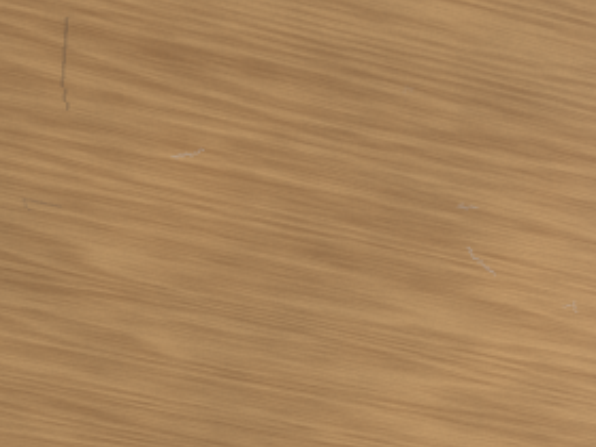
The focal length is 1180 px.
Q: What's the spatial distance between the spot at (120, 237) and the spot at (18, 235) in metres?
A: 0.022
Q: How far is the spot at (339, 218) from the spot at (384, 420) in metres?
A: 0.061
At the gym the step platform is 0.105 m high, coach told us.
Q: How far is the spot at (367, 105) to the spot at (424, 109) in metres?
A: 0.012
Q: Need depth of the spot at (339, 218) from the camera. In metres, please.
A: 0.258
